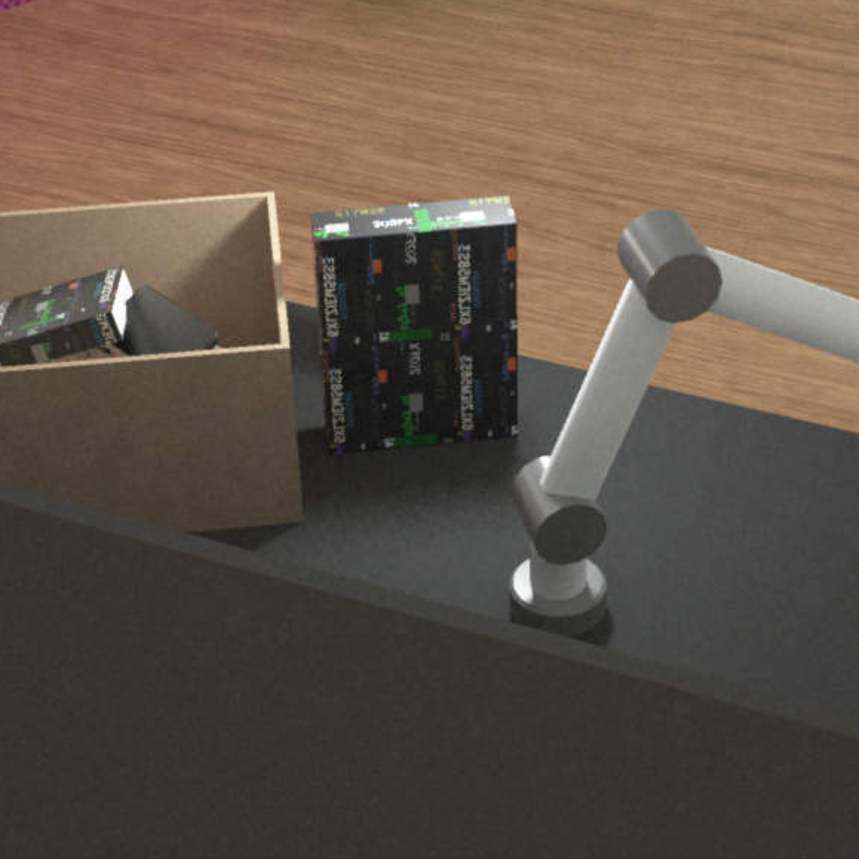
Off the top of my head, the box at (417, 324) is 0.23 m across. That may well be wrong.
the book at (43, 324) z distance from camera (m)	2.22
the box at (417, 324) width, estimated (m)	0.21
